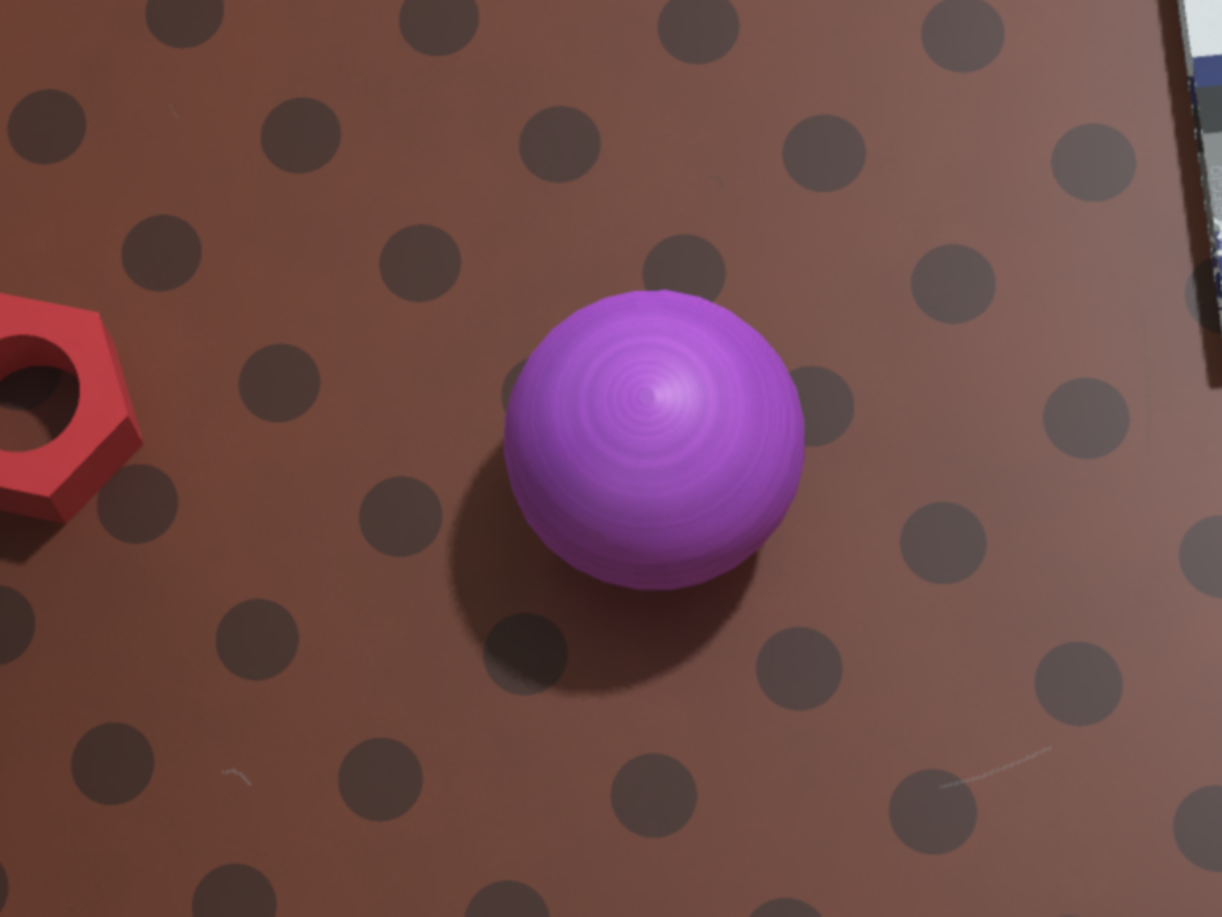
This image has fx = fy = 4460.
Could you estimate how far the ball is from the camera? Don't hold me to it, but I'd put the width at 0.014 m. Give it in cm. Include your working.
True span ≈ 5.5 cm
Endpoints: (504, 440), (803, 440)
Span in pixels = 803 − 504 = 299 px
Depth = focal length × true span ÷ span in pixels = 4460 × 5.5 ÷ 299 = 82.0 cm
